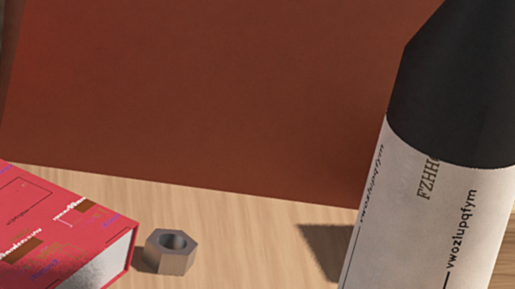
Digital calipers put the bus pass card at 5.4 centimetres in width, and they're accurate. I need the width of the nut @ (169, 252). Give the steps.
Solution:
Distance ≈ 119.4 cm
Opposite edges: (144, 246), (194, 257)
Size in pixels = sqrt((194 - 144)^2 + (257 - 246)^2) = 51 px
Focal length ≈ 2170 px
Real size = distance * size in pixels / focal length = 119.4 * 51 / 2170 = 2.8 cm
